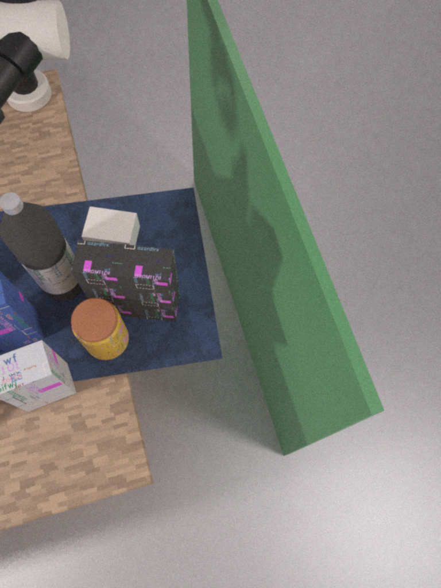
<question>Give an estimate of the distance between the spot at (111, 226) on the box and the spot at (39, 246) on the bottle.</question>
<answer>23 cm.</answer>
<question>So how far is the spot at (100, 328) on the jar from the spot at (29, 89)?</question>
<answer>66 cm.</answer>
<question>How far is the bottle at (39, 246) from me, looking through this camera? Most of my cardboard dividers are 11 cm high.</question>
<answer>82 cm.</answer>
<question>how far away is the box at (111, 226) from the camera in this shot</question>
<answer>103 cm.</answer>
